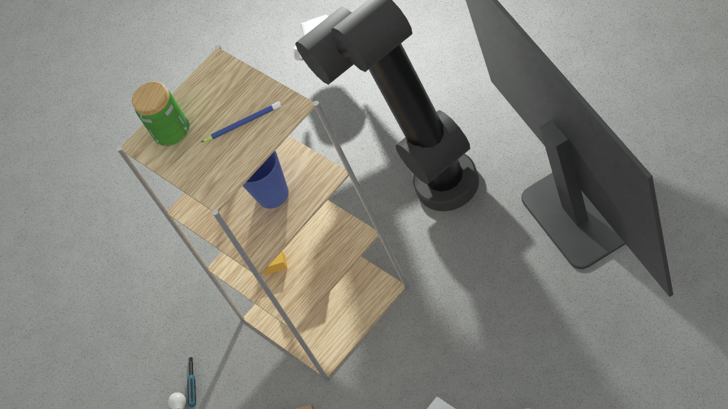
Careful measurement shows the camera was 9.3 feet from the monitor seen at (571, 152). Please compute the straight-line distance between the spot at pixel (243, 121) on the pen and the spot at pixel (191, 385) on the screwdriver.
About 2.6 feet
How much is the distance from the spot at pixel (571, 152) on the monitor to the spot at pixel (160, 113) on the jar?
About 2.8 feet
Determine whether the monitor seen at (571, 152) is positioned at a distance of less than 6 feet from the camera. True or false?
False
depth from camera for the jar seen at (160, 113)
About 8.2 feet
